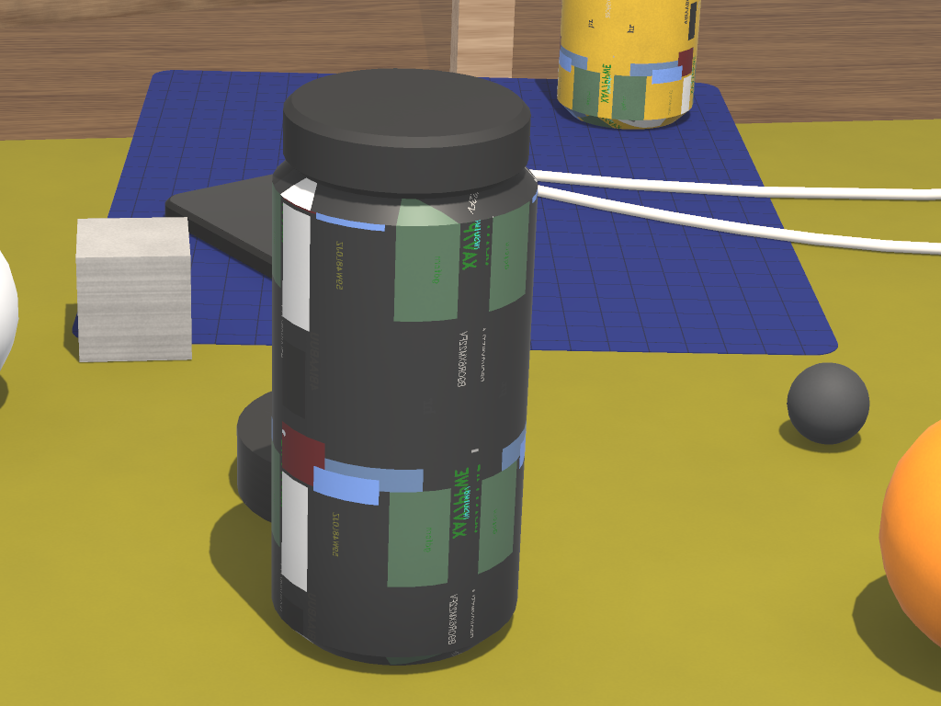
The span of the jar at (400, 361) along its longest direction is 0.15m.
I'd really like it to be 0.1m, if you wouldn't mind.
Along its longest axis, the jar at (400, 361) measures 0.15m.
